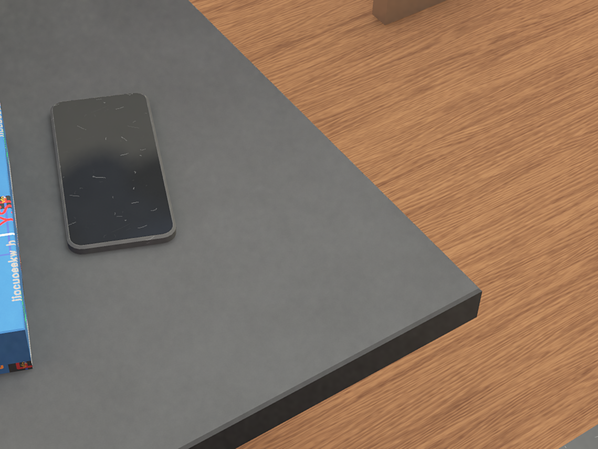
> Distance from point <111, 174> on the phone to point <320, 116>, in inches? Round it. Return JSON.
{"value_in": 49}
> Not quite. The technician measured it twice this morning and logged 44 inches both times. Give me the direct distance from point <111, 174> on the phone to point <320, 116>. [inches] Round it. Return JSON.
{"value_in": 44}
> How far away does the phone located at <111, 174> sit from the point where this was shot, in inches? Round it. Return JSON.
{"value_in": 30}
